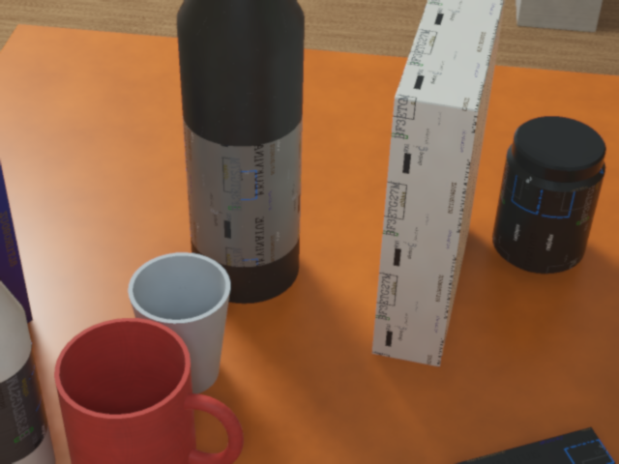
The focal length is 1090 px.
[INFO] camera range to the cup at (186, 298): 80 centimetres
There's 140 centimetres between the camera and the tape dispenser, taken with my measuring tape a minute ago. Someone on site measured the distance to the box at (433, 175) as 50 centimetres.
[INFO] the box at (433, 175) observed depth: 50 centimetres
